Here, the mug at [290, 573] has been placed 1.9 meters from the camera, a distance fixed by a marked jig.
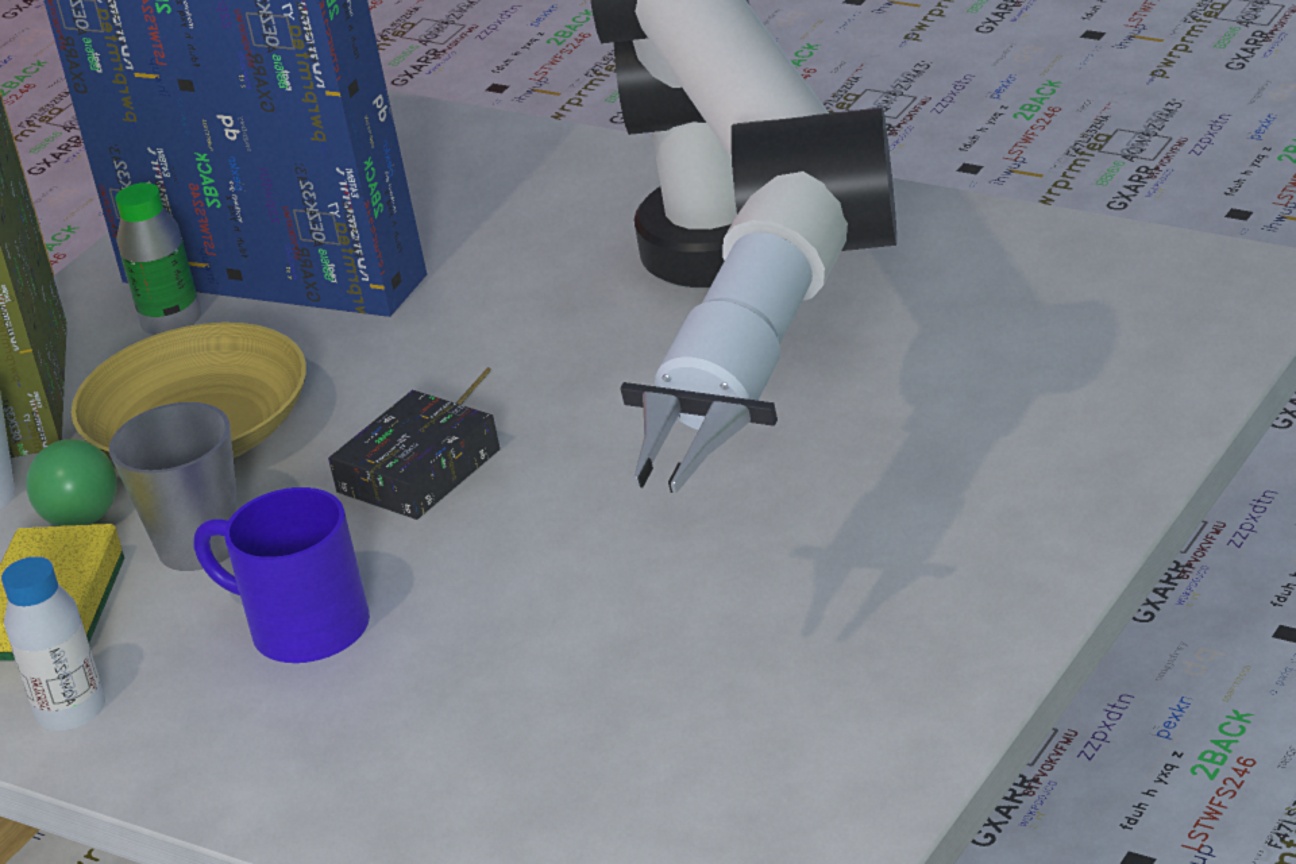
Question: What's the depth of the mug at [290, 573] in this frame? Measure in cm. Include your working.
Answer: Depth ≈ 190.0 cm (as stated)
So the depth is 190.0 cm.
